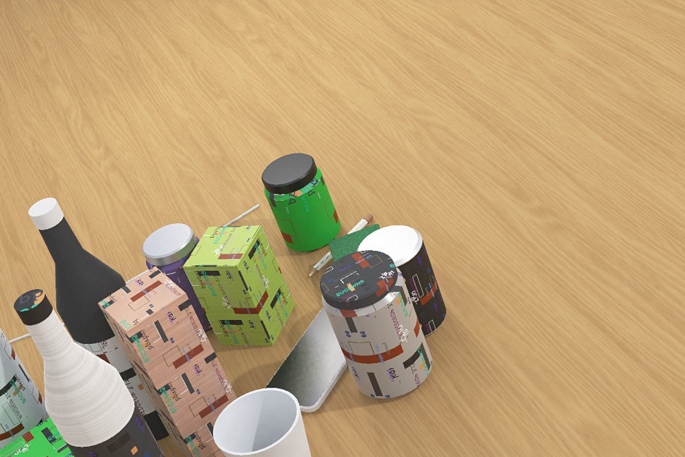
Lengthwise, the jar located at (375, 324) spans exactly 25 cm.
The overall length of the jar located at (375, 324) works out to 25 cm.
